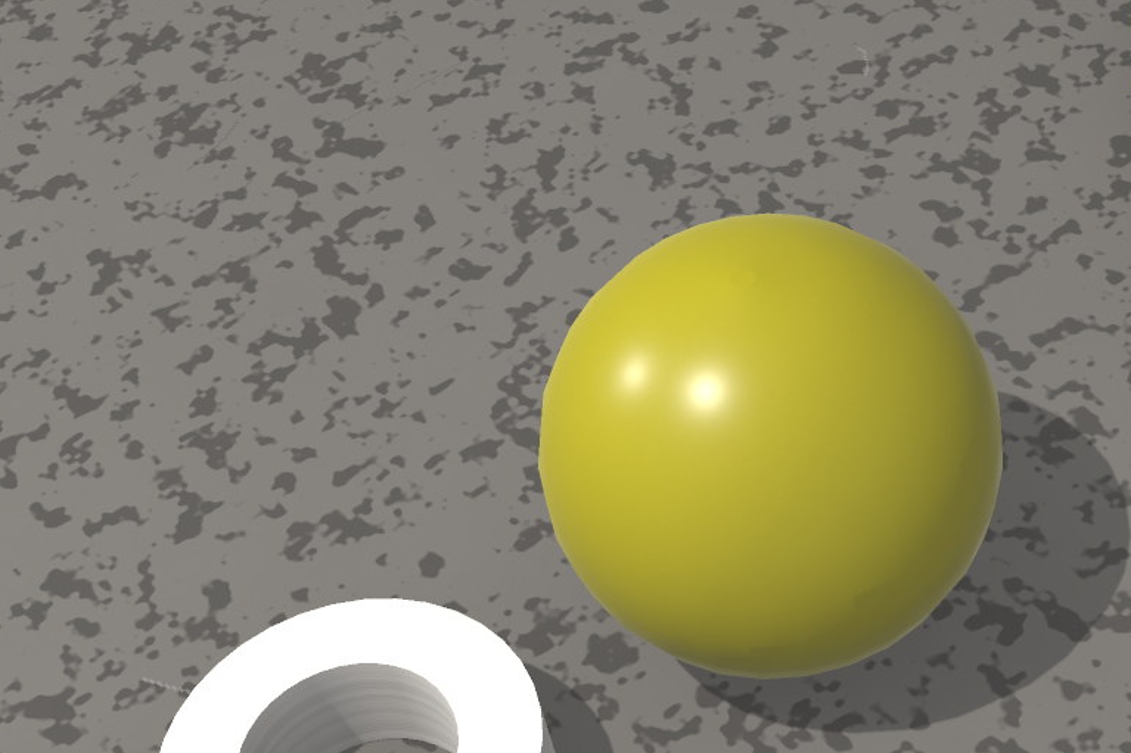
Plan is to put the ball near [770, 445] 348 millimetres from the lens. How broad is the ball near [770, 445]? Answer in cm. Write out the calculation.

Depth ≈ 31.3 cm
Edge pixels: (606, 610), (933, 283)
Size in the image = sqrt((933 - 606)^2 + (610 - 283)^2) = 462 px
Focal length ≈ 2260 px
Actual size = depth * size in the image / focal length = 31.3 * 462 / 2260 = 6.4 cm
